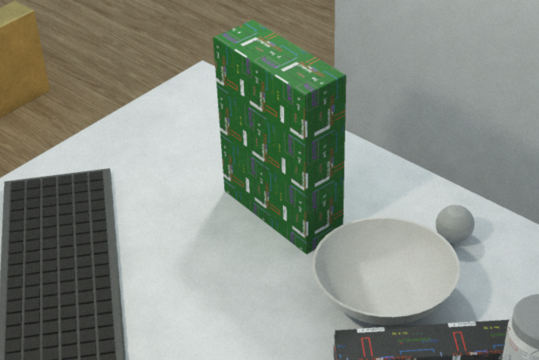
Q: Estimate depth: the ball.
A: 1.157 m
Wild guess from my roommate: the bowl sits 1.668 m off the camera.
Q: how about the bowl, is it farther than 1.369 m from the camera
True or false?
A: false
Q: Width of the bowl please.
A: 0.151 m
